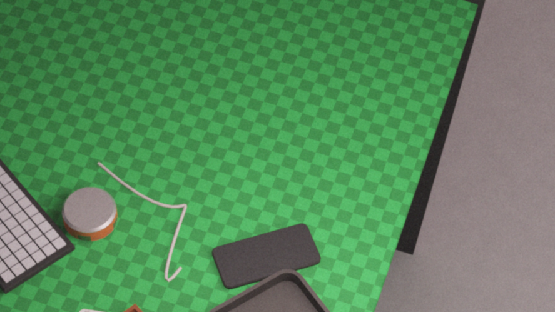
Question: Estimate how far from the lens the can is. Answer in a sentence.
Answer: It's about 1.93 metres away.

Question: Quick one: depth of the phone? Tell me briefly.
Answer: Depth: 1.93 metres.

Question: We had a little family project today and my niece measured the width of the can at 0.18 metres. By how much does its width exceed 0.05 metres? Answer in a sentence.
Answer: That would be 0.13 metres.

